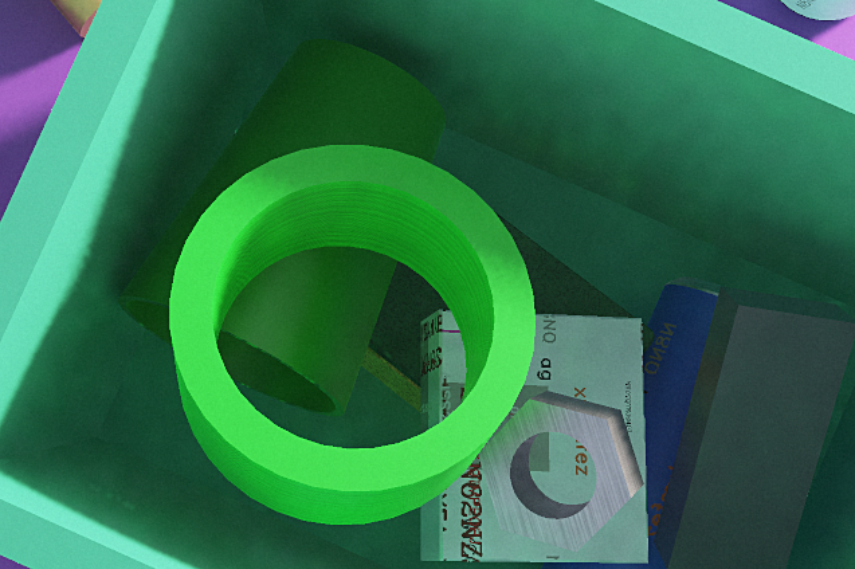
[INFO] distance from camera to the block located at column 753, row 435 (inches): 18.2
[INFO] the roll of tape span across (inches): 3.8
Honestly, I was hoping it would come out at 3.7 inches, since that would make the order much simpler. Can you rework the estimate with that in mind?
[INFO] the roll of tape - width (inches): 3.8
